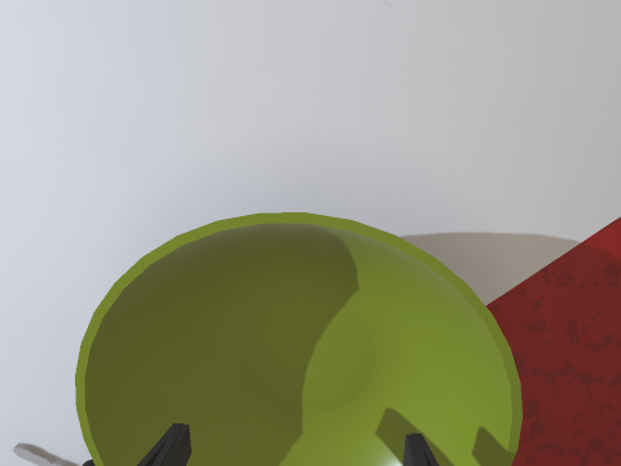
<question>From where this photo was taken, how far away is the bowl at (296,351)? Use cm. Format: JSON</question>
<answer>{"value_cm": 15.8}</answer>
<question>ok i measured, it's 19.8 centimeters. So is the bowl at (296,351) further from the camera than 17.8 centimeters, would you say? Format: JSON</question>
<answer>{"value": true}</answer>
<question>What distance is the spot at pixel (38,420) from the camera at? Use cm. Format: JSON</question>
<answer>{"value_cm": 23.1}</answer>
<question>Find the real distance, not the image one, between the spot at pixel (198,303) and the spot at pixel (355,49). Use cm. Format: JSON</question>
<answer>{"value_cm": 13.3}</answer>
